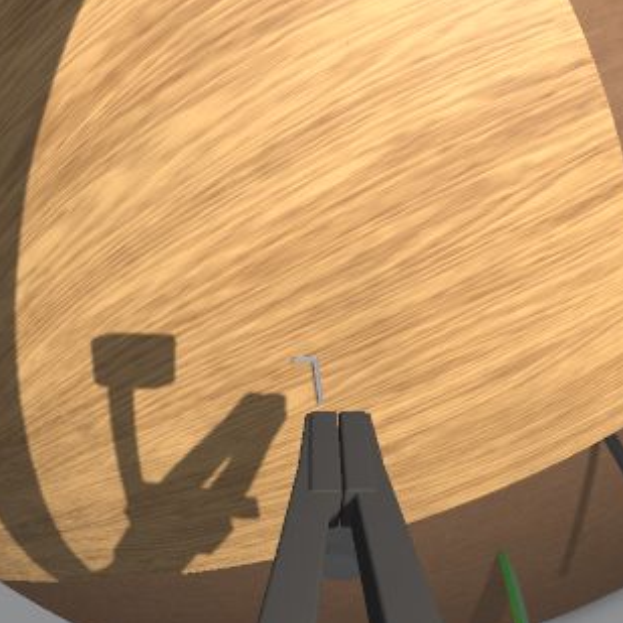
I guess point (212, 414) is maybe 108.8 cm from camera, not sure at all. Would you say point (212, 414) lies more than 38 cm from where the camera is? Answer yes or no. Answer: no
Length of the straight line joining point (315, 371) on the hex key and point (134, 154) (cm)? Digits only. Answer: 14.6
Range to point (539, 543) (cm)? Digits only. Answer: 178.6
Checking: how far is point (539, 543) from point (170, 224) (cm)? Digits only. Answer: 244.4
